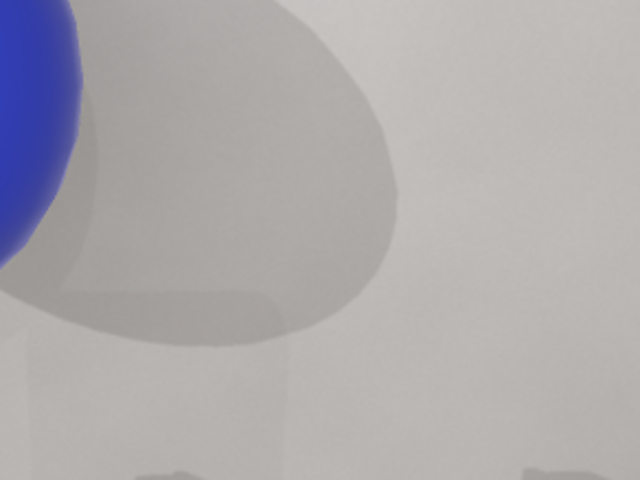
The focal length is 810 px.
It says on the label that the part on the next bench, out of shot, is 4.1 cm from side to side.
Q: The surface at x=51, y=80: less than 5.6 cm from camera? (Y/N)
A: N
